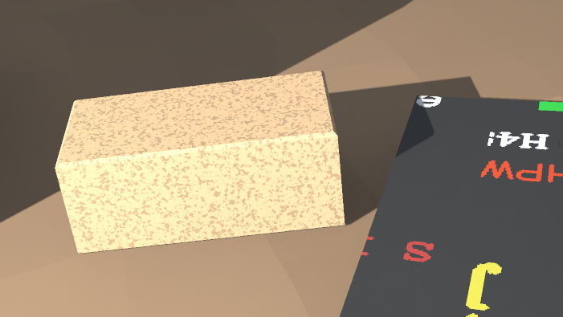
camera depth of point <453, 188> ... 8.7 inches
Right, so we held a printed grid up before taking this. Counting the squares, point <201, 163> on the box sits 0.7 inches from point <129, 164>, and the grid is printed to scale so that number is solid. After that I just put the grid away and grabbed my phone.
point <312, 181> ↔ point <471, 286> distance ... 2 inches
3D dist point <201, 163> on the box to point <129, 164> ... 0.7 inches
